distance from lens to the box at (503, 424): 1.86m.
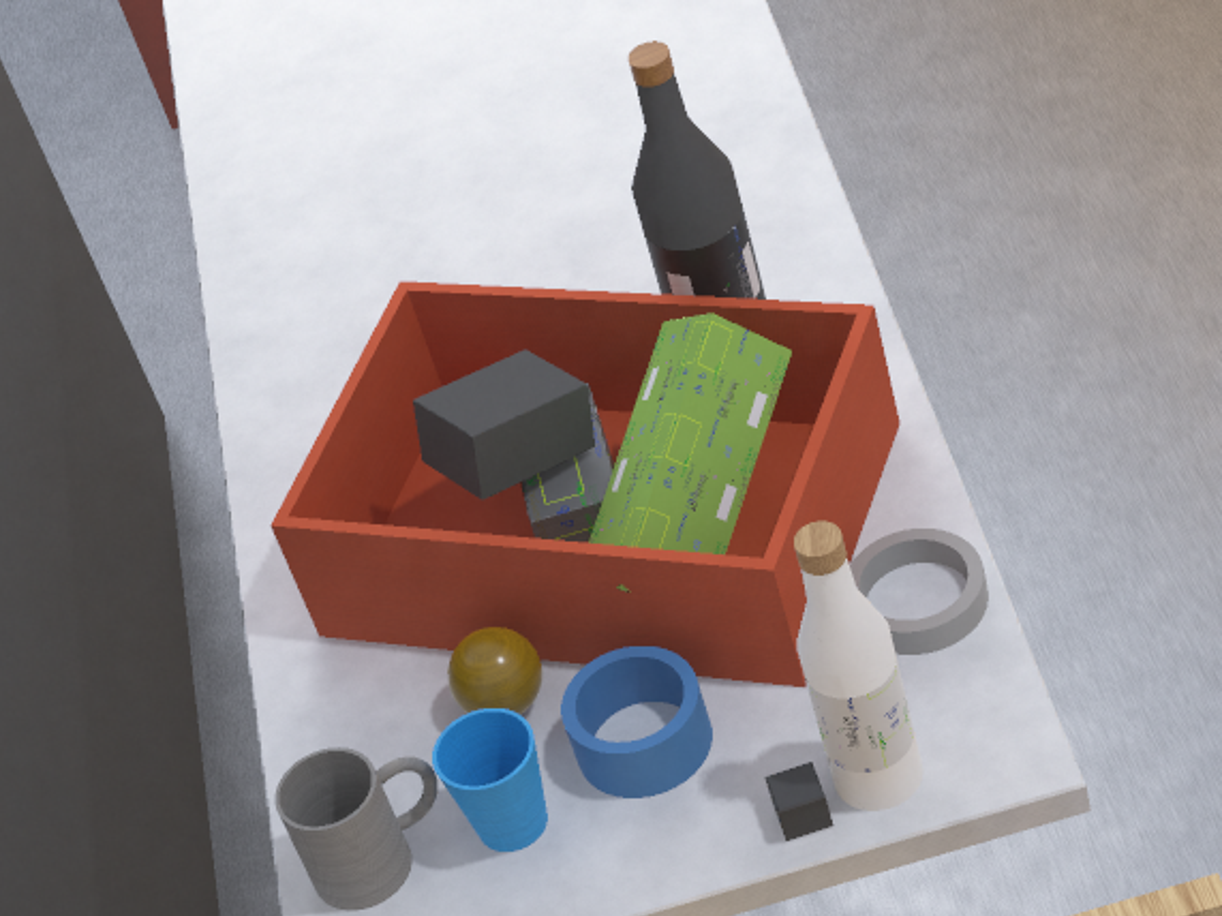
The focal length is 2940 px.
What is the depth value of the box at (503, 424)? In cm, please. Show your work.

Distance from the camera = 186.0 cm (your figure)
Answer: 186.0 cm
